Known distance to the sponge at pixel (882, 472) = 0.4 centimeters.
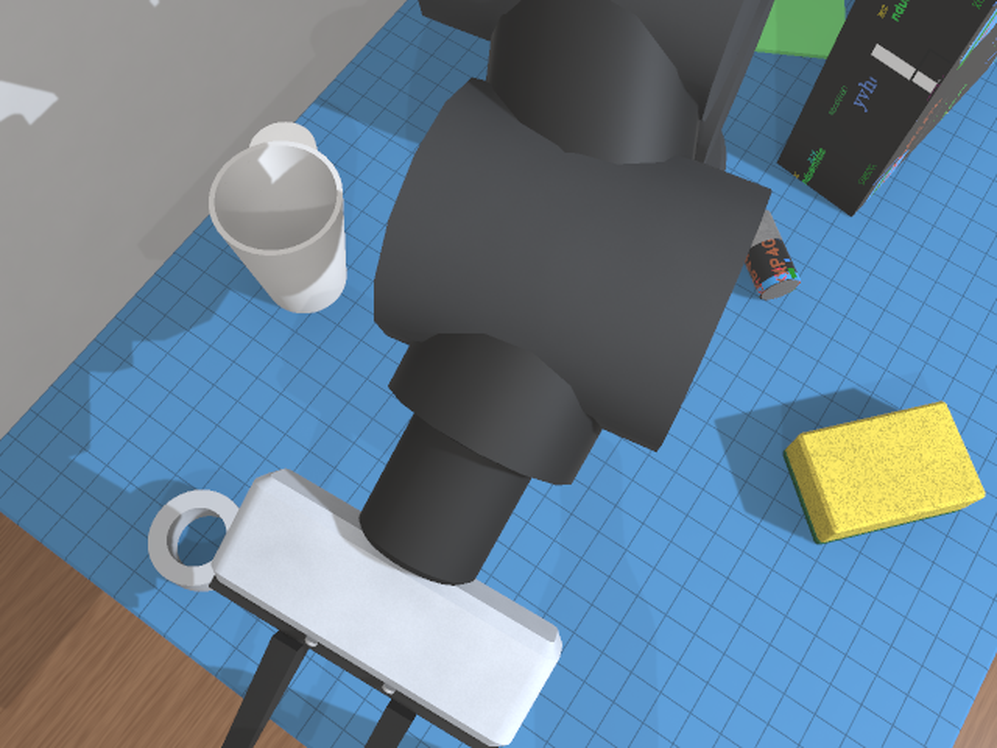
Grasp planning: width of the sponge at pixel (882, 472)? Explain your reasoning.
0.4 centimeters can't be right, so I'll go by the picture.
Distance from the camera ≈ 51.5 cm
Opposite edges: (870, 418), (896, 525)
Size in the image = √((896 - 870)² + (525 - 418)²) = 110 px
Focal length ≈ 950 px
Actual size = distance from the camera · size in the image / focal length = 51.5 · 110 / 950 = 6.0 cm
